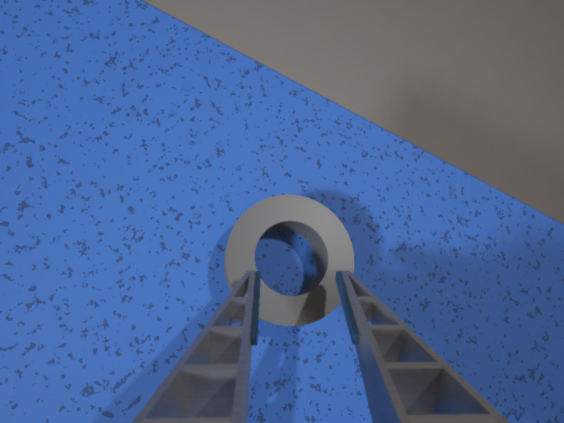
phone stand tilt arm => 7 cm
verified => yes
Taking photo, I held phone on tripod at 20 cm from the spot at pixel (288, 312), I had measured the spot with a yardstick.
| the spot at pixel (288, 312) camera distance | 20 cm |
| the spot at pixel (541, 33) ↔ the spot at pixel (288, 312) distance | 210 cm |
